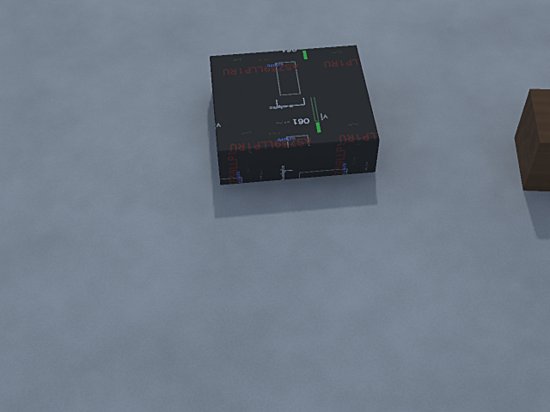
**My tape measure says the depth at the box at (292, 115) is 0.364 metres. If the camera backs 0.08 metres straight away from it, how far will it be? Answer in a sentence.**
Going by the figure you gave, it's 0.444 metres.

